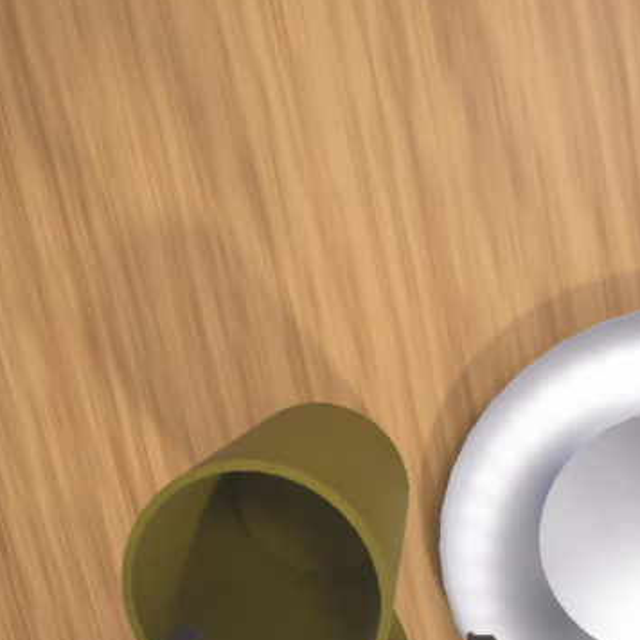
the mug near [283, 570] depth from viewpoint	24 cm
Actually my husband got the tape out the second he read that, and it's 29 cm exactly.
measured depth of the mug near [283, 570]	29 cm
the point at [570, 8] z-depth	27.2 cm
